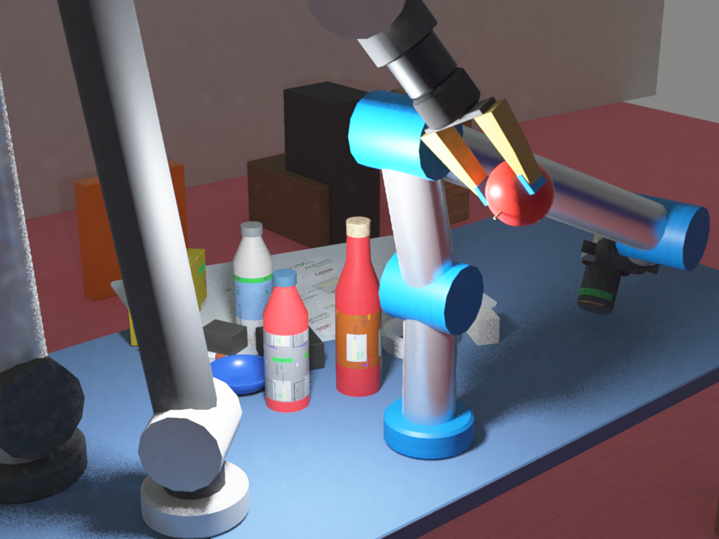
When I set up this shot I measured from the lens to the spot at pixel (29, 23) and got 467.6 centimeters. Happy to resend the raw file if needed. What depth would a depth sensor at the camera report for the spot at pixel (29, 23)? 467.6 centimeters, as you mentioned.
